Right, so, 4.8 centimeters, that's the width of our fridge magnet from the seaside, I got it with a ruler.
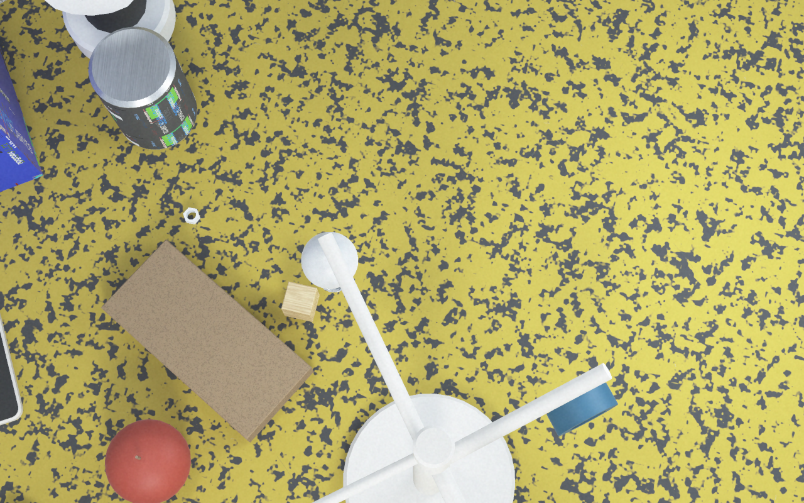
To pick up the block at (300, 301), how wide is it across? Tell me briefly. Probably around 2.9 centimeters.
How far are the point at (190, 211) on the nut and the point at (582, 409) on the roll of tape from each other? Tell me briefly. The distance is about 40.2 centimeters.
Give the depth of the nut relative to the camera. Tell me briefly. Approximately 108.1 centimeters.
